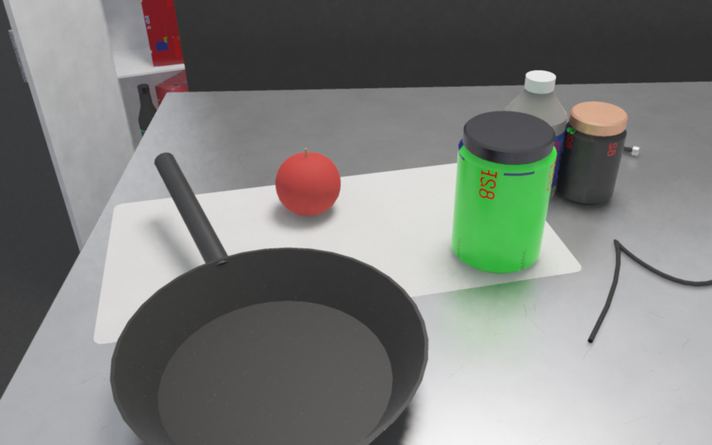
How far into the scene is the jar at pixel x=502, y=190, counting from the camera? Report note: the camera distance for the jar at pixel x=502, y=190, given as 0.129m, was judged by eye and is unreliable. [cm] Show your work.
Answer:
Physical span ≈ 15.2 cm
Edge pixels: (487, 271), (513, 111)
Span in pixels = sqrt((513 - 487)^2 + (271 - 111)^2) = 162 px
Focal length ≈ 680 px
Depth = focal length * physical span / span in pixels = 680 * 15.2 / 162 = 63.8 cm
